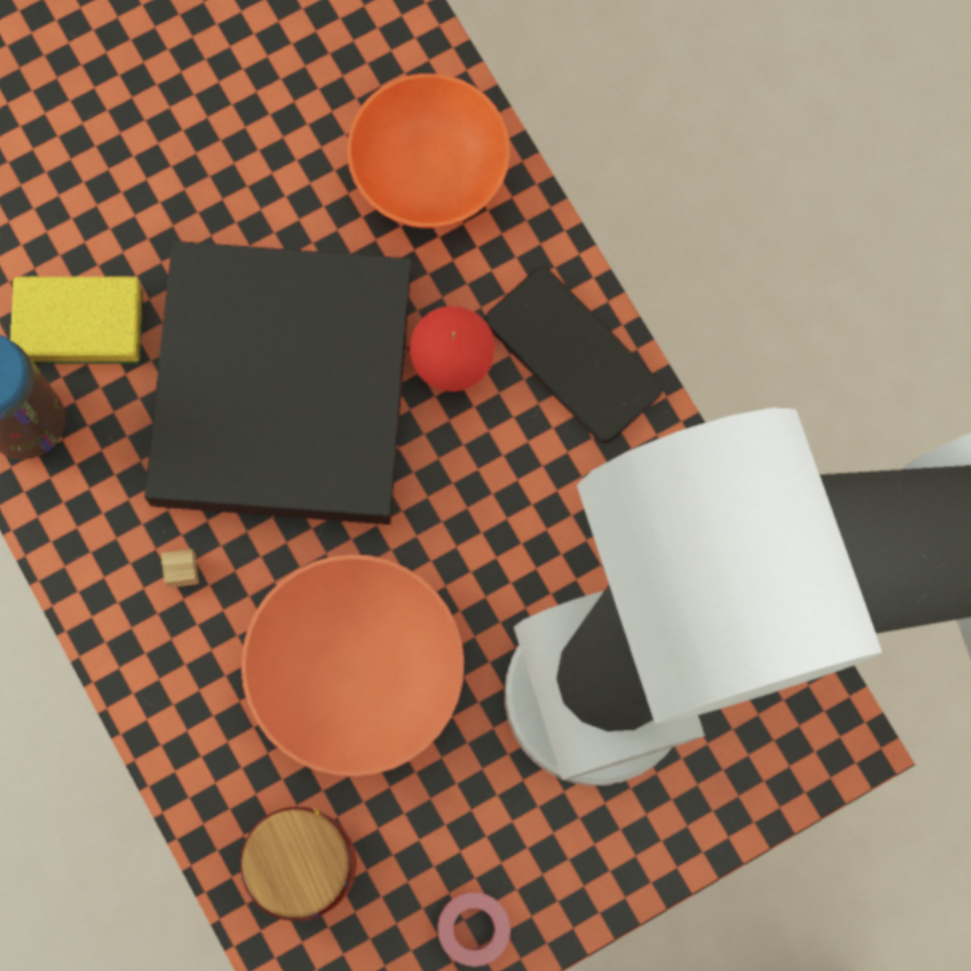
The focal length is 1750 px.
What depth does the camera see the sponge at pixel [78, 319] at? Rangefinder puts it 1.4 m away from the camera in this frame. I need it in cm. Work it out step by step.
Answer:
Depth ≈ 140.0 cm (from the question)
No estimate is needed, so the answer is 140.0 cm.
